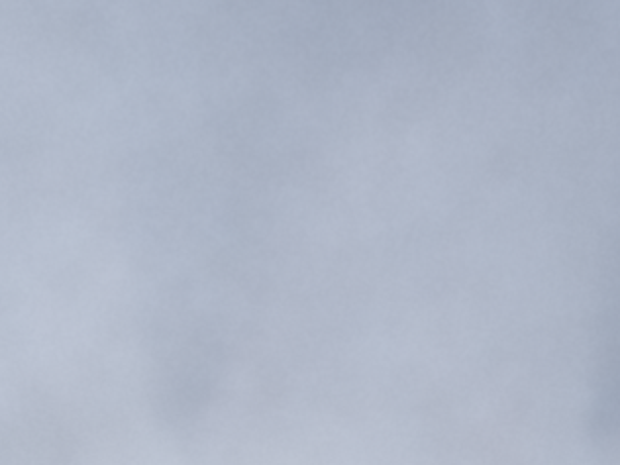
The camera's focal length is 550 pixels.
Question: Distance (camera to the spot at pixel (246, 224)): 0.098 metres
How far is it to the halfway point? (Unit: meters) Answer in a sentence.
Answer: It works out to 0.049 metres.

